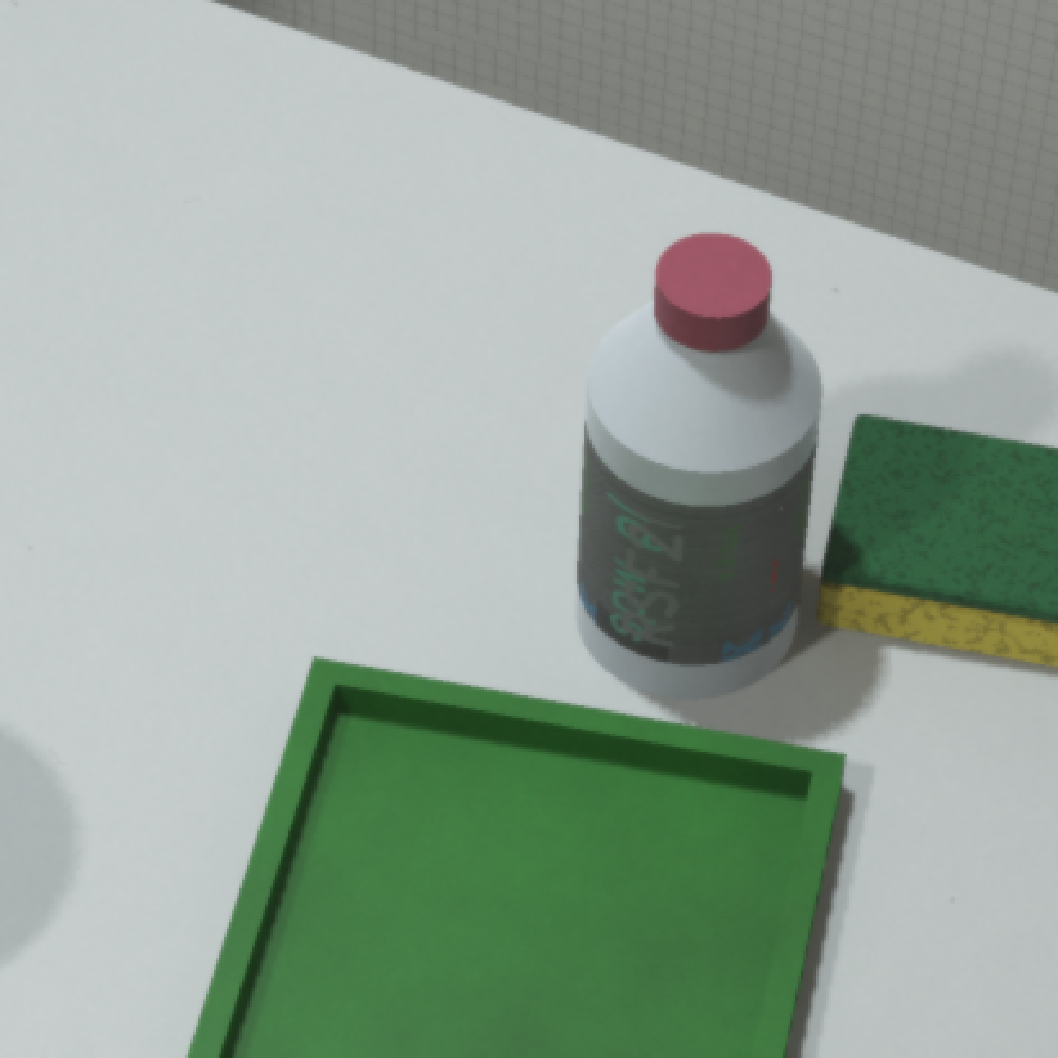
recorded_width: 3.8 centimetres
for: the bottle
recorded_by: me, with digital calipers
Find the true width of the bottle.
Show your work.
True size = 3.8 cm (as stated)
Answer: 3.8 cm
